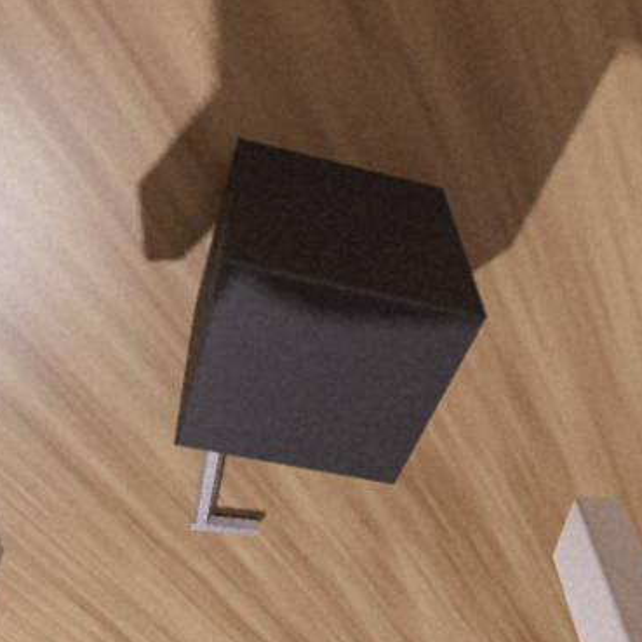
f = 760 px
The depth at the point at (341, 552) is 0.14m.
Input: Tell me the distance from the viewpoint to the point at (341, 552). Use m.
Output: 0.14m
